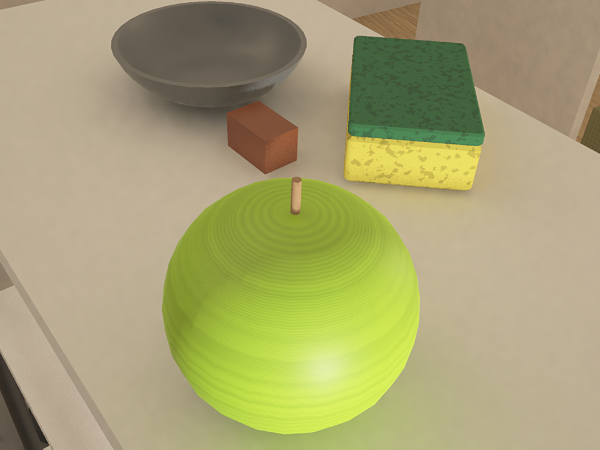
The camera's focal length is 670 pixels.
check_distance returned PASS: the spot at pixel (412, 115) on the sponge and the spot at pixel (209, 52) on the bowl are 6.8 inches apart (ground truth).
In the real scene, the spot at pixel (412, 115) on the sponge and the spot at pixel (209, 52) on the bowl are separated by 6.8 inches, point to point.
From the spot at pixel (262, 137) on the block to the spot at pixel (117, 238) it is 3.6 inches.
